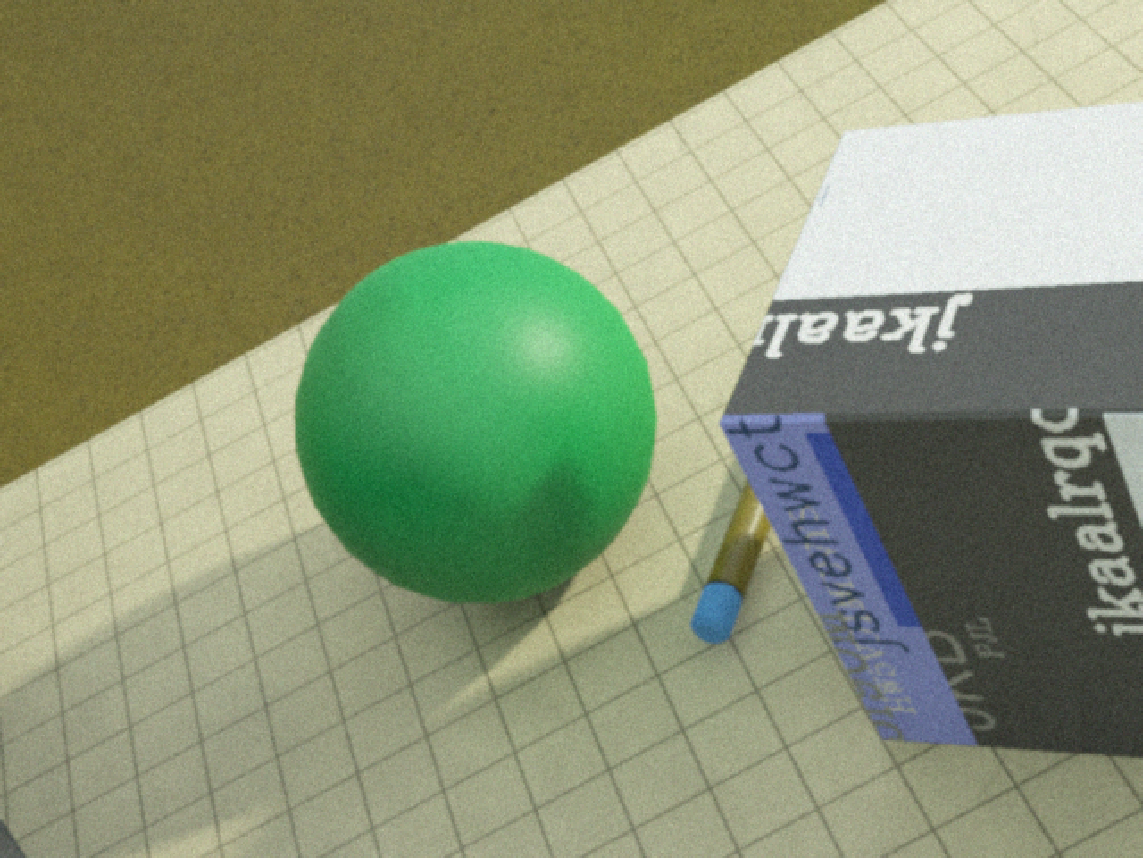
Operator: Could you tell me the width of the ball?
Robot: Approximately 6.5 centimetres
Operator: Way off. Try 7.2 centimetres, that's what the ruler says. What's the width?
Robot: 7.2 centimetres
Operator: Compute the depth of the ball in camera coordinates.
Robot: Approximately 39 centimetres
